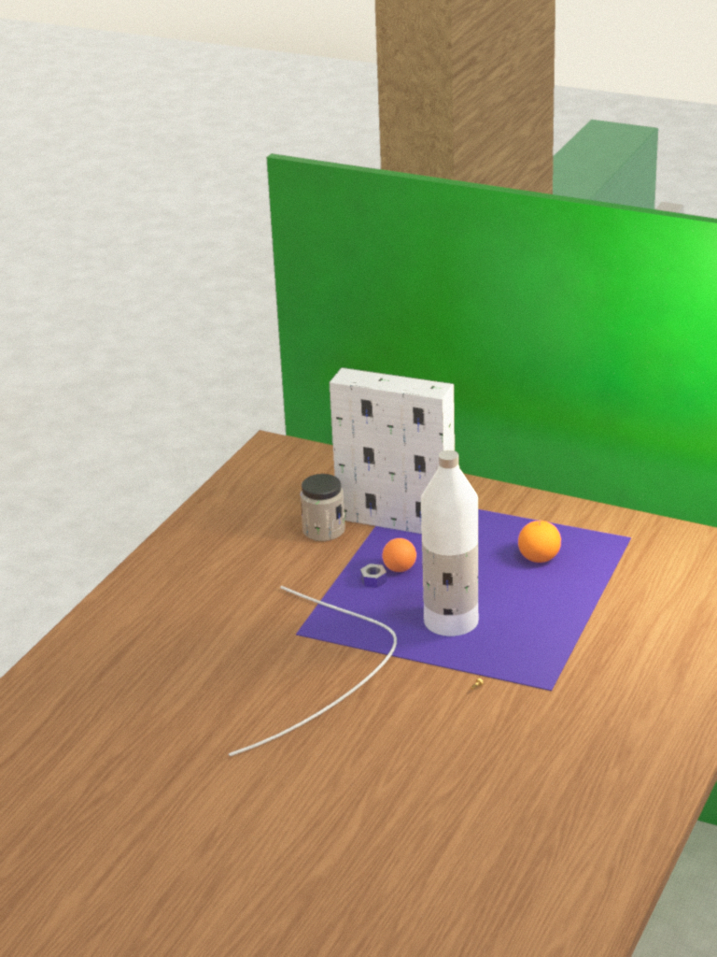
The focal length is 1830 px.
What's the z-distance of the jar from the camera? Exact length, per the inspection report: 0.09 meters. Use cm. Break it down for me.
Physical size ≈ 9.0 cm (given)
Endpoints: (320, 474), (324, 540)
Size in pixels = sqrt((324 - 320)^2 + (540 - 474)^2) = 66 px
Distance from the camera = focal length * physical size / size in pixels = 1830 * 9.0 / 66 = 249.5 cm
